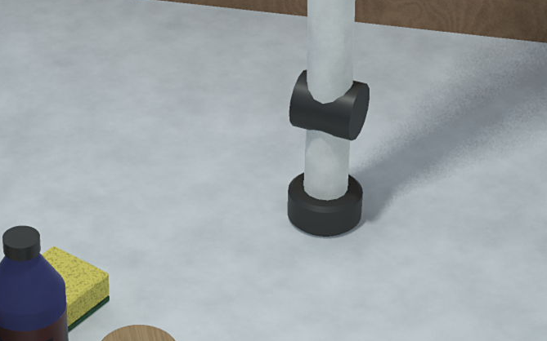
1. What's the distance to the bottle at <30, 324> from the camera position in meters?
1.45 m
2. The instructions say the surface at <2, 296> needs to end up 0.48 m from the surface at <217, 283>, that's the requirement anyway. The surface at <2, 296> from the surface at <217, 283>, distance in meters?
0.28 m
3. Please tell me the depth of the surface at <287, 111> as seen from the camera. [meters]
1.91 m
